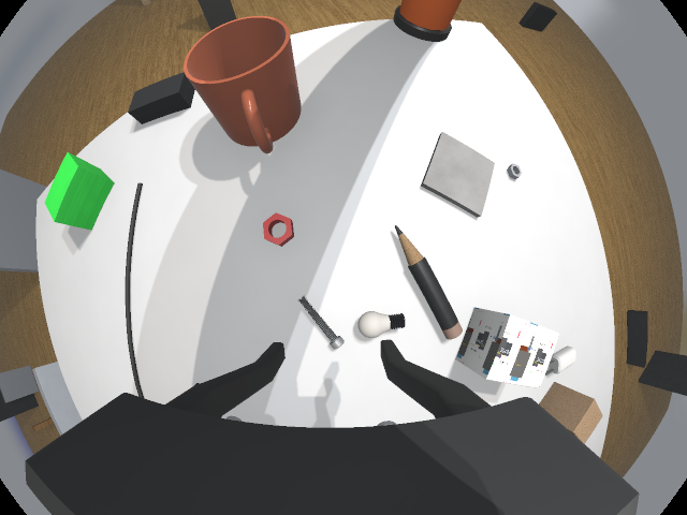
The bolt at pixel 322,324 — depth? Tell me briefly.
Estimated at 22 centimetres.
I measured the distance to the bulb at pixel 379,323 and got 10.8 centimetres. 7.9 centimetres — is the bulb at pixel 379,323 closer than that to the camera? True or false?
false
